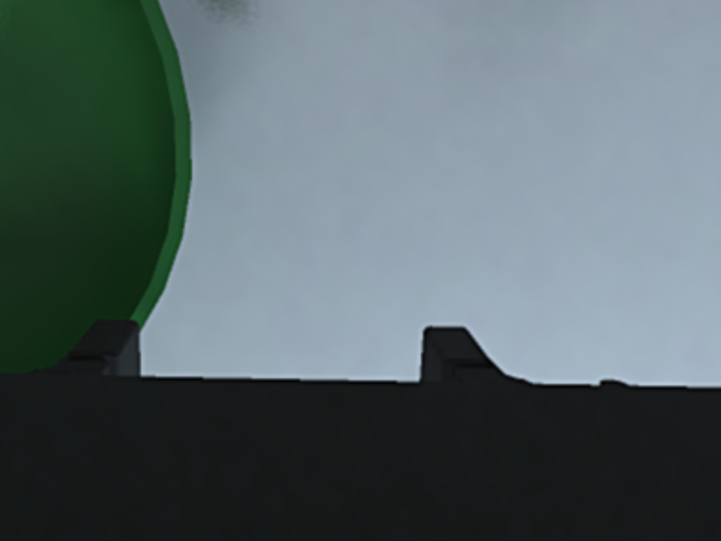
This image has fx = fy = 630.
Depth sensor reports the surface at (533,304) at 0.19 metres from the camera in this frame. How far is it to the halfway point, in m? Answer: 0.095 metres
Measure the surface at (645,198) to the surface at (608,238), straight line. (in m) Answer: approx. 0.014 metres
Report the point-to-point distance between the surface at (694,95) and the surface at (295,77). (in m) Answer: approx. 0.107 metres
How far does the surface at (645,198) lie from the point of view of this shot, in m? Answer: approx. 0.185 metres
